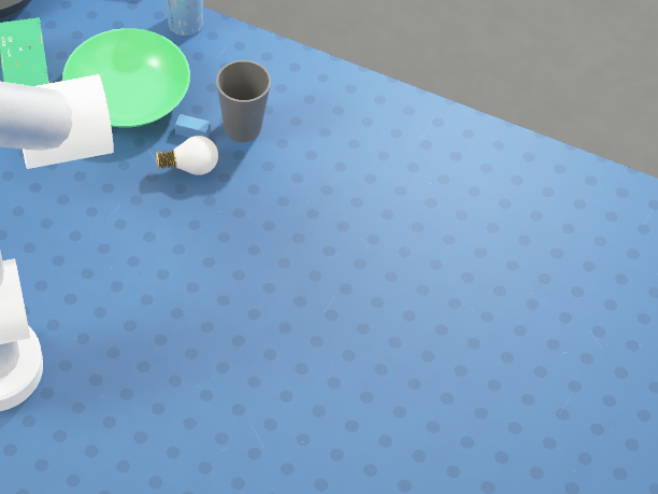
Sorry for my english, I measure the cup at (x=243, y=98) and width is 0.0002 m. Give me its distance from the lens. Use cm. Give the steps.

0.0002 m can't be right, so I'll go by the picture.
Real size ≈ 6.4 cm
Edge pixels: (219, 101), (267, 101)
Apparent size = 267 - 219 = 48 px
Focal length ≈ 1600 px
Depth = focal length * real size / apparent size = 1600 * 6.4 / 48 = 213.3 cm
